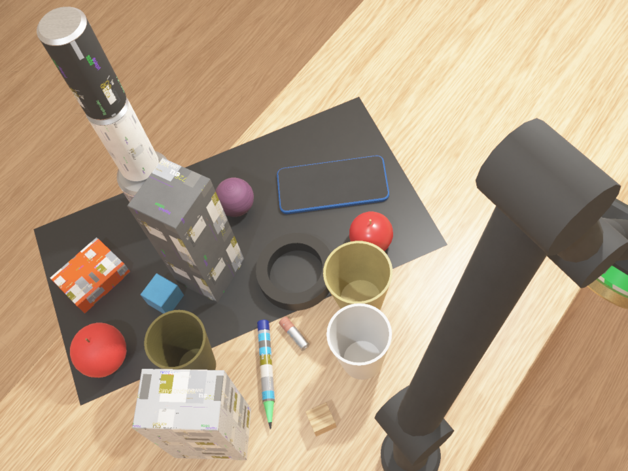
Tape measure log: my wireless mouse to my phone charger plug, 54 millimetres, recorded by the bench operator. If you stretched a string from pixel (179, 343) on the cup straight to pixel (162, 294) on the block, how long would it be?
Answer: Approximately 74 millimetres
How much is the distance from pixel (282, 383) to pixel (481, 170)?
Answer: Approximately 584 millimetres
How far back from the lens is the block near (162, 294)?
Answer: Approximately 960 millimetres
